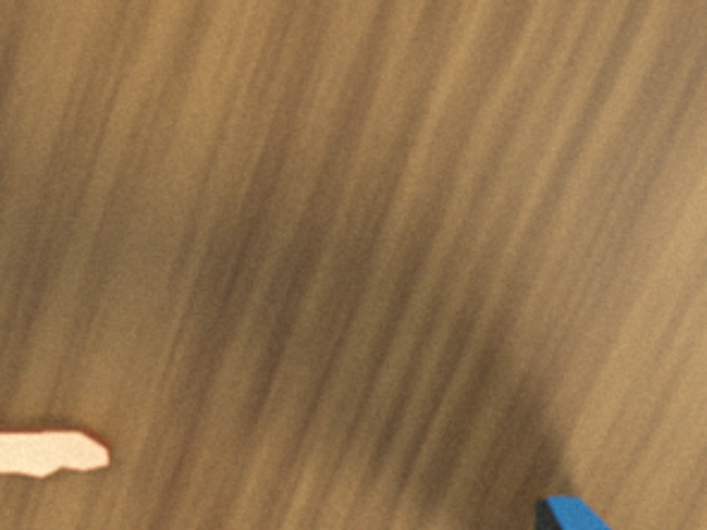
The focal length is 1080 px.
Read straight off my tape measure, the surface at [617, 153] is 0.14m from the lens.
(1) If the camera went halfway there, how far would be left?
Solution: 0.07m
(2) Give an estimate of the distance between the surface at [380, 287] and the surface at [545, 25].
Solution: 0.04m
